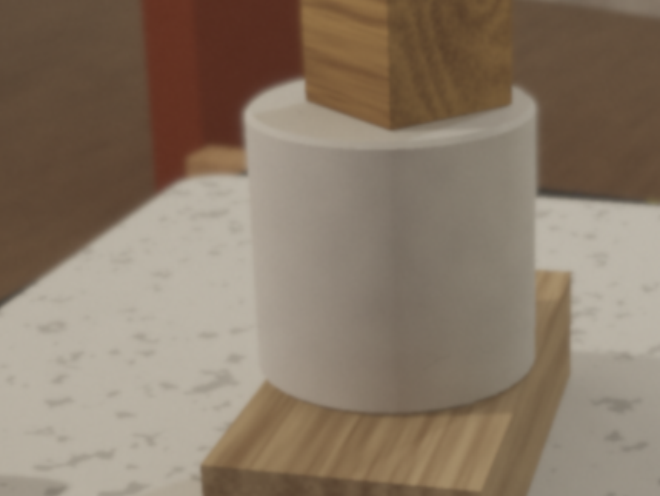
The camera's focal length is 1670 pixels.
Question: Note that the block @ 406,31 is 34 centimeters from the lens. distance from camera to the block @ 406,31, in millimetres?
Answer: 340

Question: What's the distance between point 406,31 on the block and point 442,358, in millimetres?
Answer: 69

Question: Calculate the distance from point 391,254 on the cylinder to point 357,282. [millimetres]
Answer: 10

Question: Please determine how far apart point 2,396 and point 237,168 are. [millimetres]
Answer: 1935

